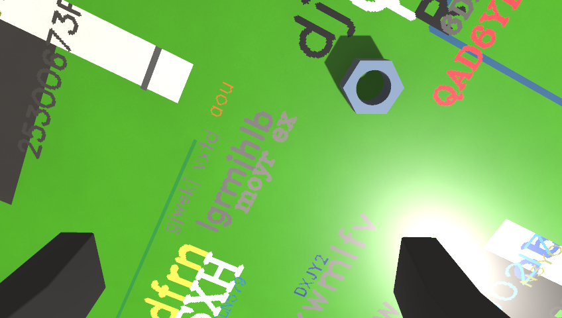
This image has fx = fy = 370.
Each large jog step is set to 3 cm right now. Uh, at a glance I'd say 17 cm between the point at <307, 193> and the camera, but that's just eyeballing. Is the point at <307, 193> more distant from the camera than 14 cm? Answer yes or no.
yes
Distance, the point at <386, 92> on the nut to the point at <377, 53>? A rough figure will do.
2 cm
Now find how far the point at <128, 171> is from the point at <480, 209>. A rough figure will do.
20 cm
